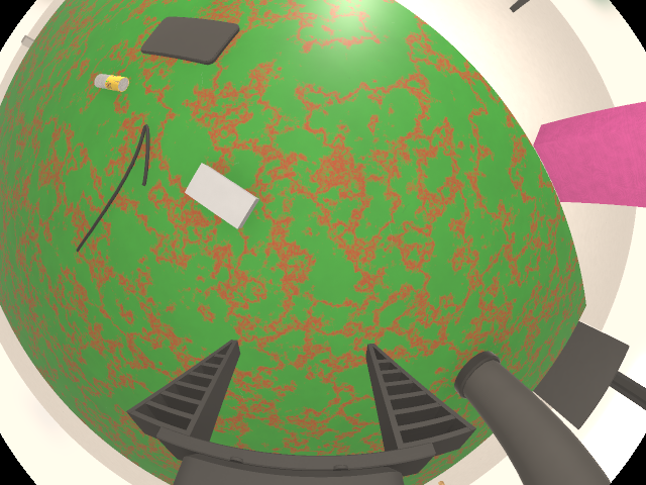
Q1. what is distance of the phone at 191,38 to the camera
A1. 7 inches

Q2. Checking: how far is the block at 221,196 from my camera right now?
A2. 8.1 inches

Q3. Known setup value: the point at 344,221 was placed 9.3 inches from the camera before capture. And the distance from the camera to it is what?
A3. 9.3 inches

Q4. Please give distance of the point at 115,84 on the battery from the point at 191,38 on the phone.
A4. 4.5 inches

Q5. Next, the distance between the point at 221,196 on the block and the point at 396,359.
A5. 11 inches

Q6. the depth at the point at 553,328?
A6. 12.2 inches

